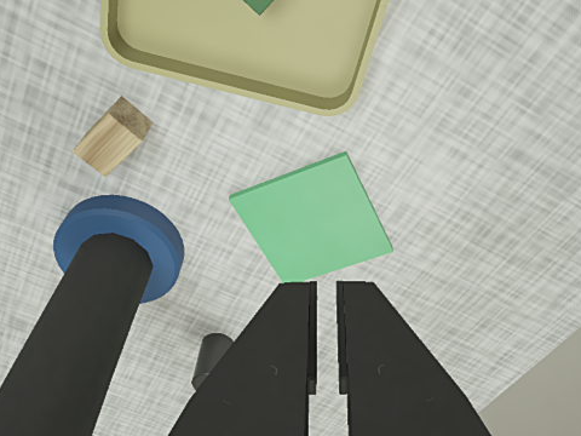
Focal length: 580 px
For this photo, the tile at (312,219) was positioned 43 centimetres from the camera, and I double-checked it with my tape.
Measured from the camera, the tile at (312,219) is 43 centimetres away.
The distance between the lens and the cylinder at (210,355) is 50 centimetres.
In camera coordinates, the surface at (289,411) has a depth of 8 centimetres.
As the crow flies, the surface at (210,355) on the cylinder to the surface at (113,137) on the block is 21 centimetres.
